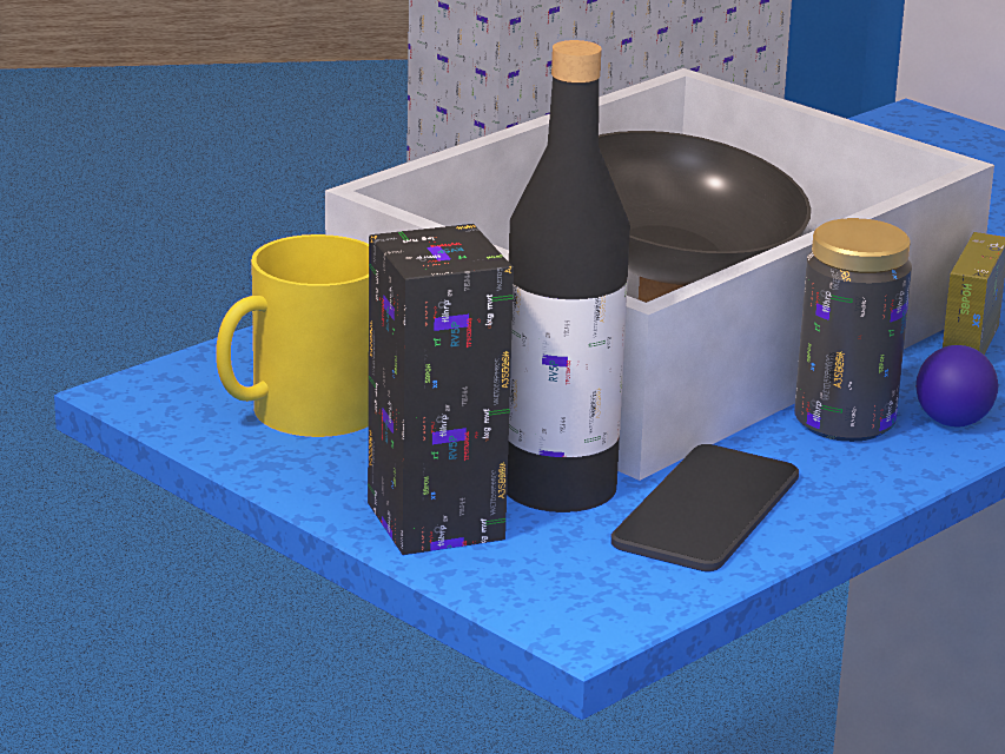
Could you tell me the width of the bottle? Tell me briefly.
Approximately 7 centimeters.

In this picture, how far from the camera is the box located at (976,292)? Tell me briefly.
194 centimeters from the camera.

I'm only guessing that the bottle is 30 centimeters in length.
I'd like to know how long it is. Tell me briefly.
It comes to about 31 centimeters.

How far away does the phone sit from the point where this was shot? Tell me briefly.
174 centimeters, roughly.

